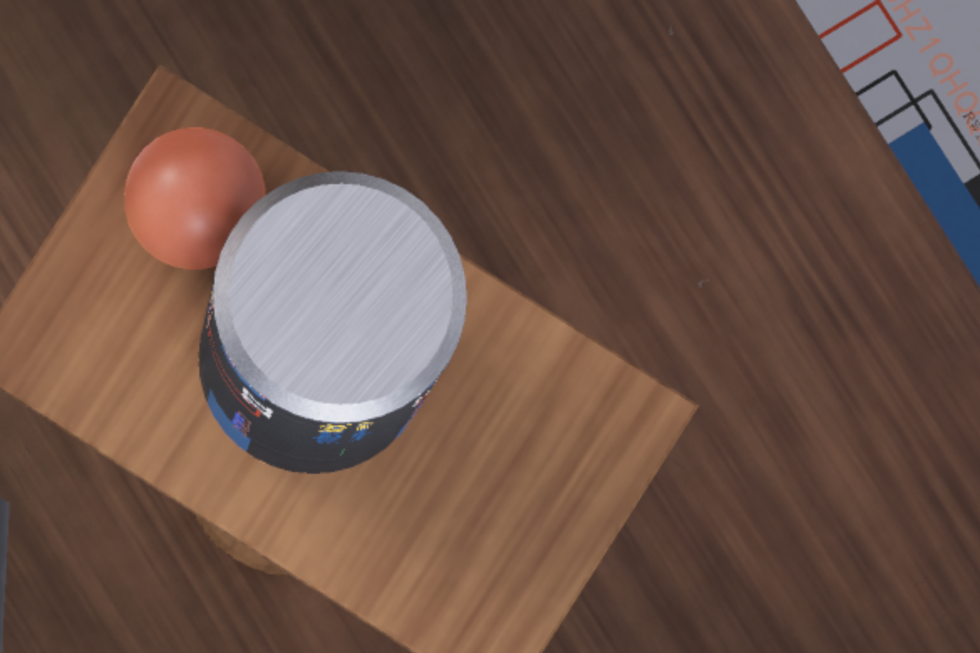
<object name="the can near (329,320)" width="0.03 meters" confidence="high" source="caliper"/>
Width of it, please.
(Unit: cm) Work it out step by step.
Physical span = 3.0 cm (from the question)
There's nothing to calculate: the width is 3.0 cm.
